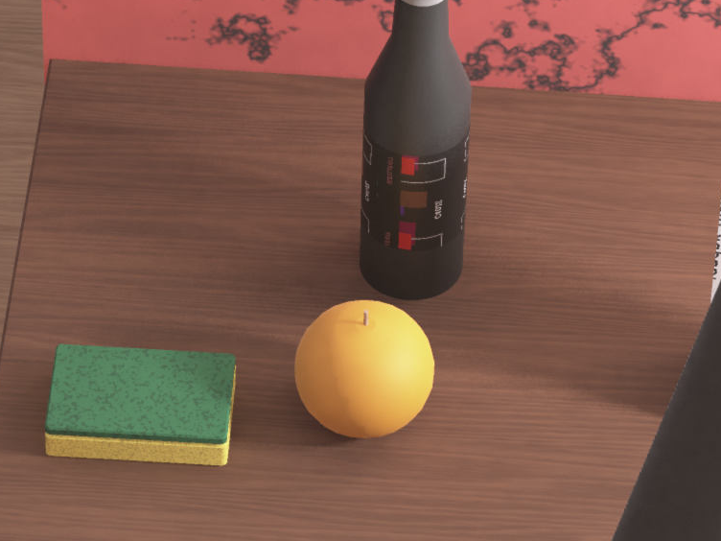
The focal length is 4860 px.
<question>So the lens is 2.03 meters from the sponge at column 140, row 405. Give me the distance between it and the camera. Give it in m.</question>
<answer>2.03 meters.</answer>
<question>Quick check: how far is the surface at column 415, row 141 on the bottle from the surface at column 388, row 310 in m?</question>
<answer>0.07 meters.</answer>
